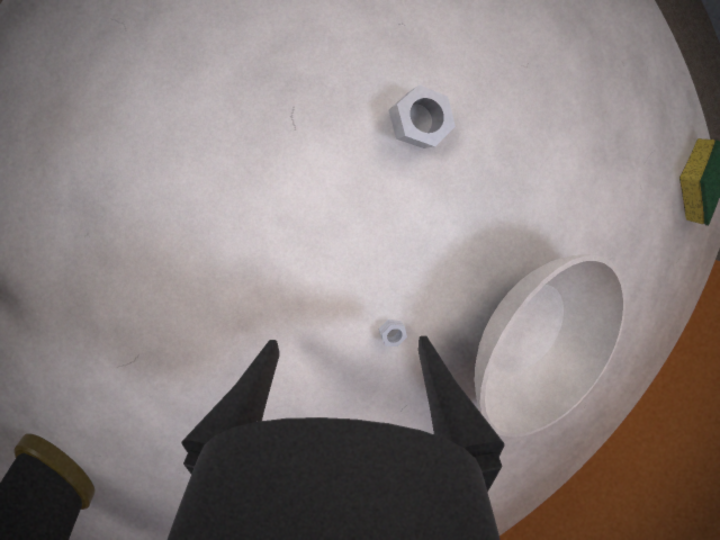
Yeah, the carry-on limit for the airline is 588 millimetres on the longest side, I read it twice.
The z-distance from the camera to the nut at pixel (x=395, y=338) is 169 millimetres.
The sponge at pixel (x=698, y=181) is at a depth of 172 millimetres.
